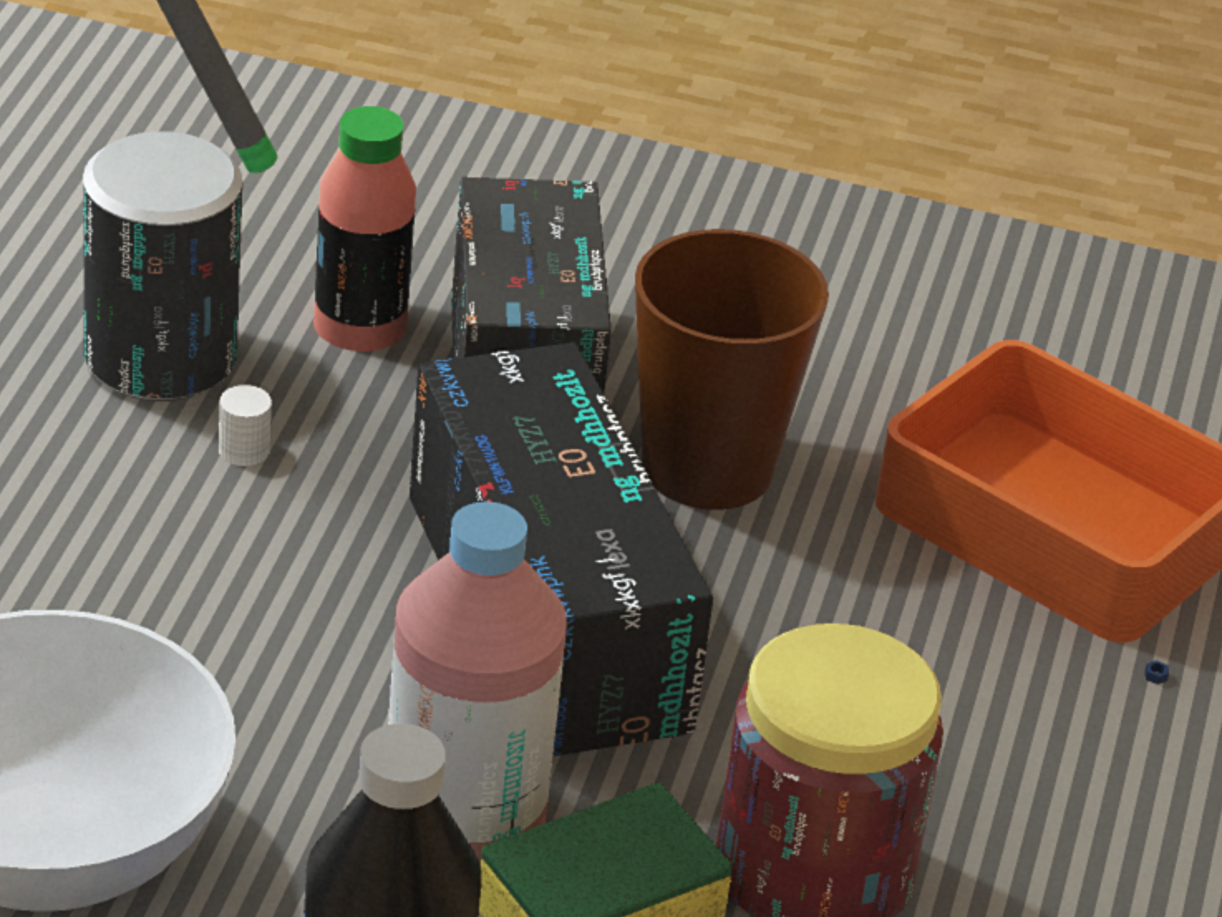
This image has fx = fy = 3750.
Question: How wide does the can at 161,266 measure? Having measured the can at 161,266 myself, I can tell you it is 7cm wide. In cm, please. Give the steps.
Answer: True size ≈ 7.0 cm (your figure)
Answer: 7.0 cm
